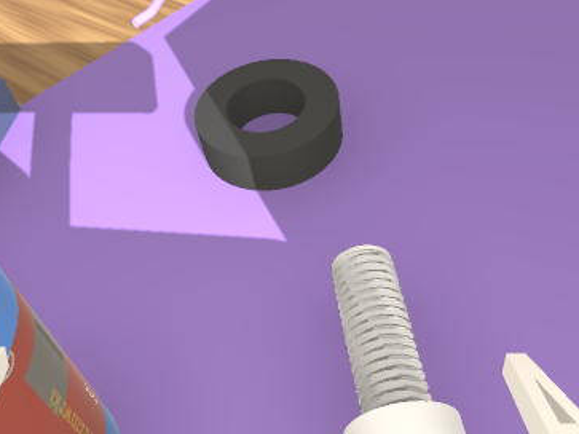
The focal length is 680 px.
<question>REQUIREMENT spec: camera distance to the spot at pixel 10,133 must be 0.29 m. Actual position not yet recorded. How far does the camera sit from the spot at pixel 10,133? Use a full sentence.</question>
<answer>The depth of the spot at pixel 10,133 is 0.312 m.</answer>
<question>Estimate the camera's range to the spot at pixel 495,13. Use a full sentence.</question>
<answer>The range from the camera to the spot at pixel 495,13 is 0.319 m.</answer>
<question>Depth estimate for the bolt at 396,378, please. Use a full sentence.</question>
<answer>The bolt at 396,378 sits 0.184 m from the camera.</answer>
